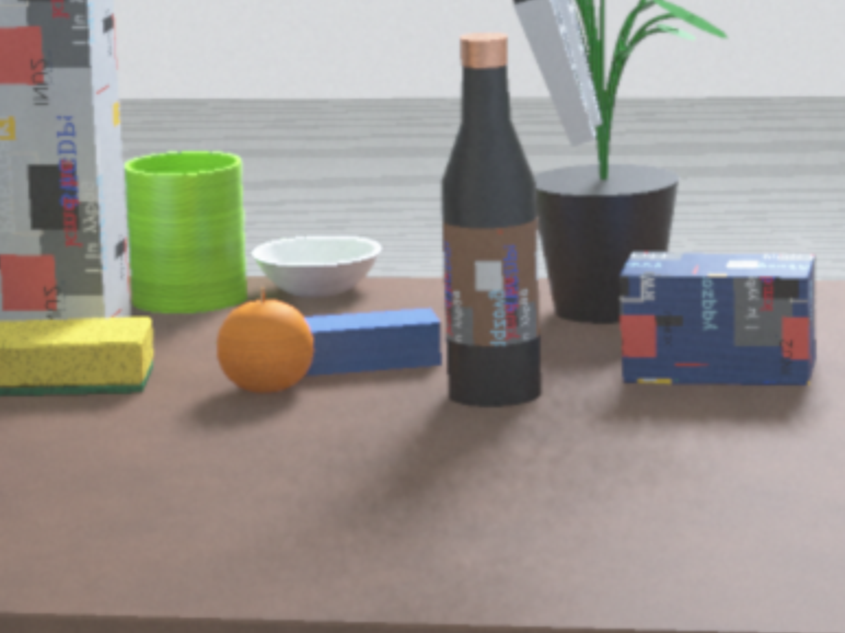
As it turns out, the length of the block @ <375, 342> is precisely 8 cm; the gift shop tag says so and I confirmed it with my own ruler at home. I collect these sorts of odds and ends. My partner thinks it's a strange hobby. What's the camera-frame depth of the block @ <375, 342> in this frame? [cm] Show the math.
Real size ≈ 8.0 cm, as given
Opposite edges: (314, 346), (438, 336)
Size in the image = sqrt((438 - 314)^2 + (346 - 336)^2) = 124 px
Focal length ≈ 3460 px
Distance = focal length * real size / size in the image = 3460 * 8.0 / 124 = 223.2 cm
